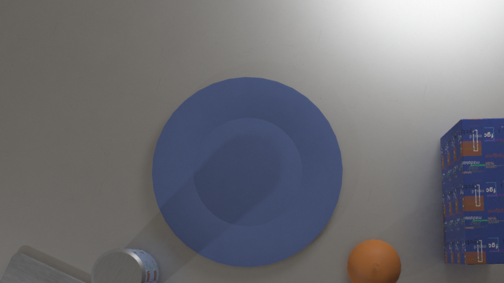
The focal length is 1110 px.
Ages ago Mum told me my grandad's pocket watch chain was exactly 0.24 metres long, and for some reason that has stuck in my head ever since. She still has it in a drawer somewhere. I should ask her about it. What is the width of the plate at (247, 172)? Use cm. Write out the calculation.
Distance ≈ 145.2 cm
Edge pixels: (162, 214), (332, 129)
Size in pixels = √((332 − 162)² + (214 − 129)²) = 190 px
Actual size = distance × size in pixels / focal length = 145.2 × 190 / 1110 = 24.9 cm
